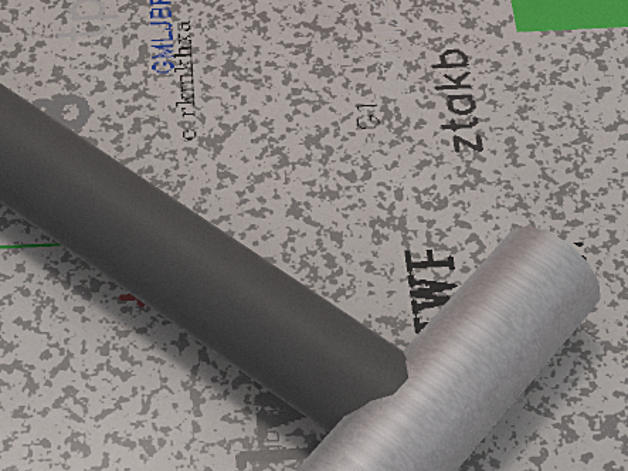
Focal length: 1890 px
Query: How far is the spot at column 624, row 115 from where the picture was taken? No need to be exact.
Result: 0.5 m.
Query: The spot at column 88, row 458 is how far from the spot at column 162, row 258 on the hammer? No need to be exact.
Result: 0.05 m.
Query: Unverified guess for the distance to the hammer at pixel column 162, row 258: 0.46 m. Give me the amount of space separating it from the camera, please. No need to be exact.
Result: 0.44 m.
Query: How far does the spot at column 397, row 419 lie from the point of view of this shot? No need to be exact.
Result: 0.42 m.
